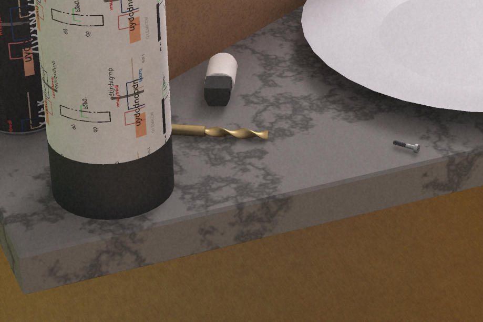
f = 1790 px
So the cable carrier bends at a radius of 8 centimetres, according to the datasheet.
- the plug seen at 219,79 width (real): 2 centimetres
